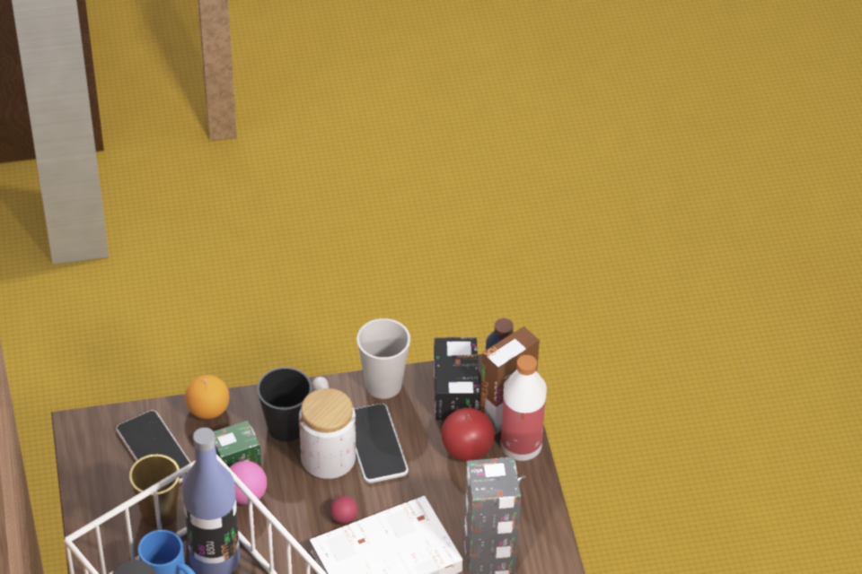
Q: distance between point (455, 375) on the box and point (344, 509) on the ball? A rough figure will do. About 0.3 metres apart.
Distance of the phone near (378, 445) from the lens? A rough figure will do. Depth: 3.8 metres.
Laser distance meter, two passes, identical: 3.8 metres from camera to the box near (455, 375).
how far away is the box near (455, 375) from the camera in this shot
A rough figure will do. The camera is 3.8 metres from the box near (455, 375).
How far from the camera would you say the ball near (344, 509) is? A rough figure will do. 3.7 metres.
